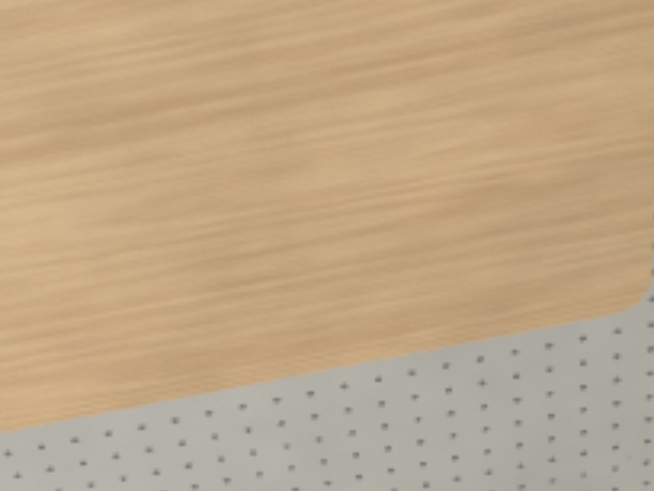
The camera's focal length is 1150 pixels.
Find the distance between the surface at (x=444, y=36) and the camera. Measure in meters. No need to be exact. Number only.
0.28
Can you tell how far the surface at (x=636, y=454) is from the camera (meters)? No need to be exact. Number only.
0.4
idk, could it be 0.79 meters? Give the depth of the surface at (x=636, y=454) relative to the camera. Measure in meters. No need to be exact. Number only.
0.4
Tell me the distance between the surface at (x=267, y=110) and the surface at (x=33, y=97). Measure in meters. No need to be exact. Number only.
0.06
